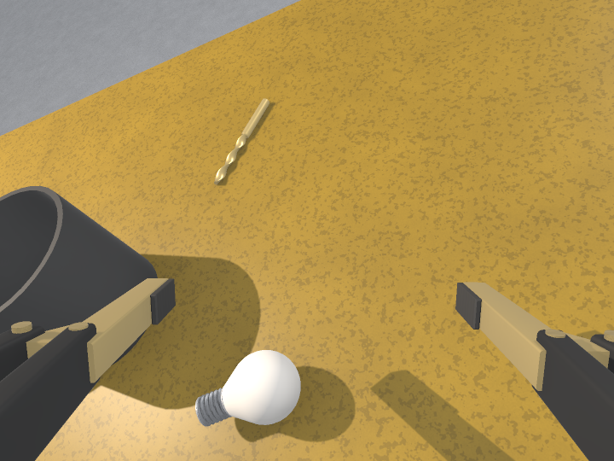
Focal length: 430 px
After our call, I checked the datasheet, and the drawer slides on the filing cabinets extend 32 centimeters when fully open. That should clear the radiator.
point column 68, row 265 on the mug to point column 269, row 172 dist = 13.3 centimeters
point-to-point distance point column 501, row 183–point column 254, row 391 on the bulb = 16.1 centimeters
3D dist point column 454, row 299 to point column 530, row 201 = 6.4 centimeters
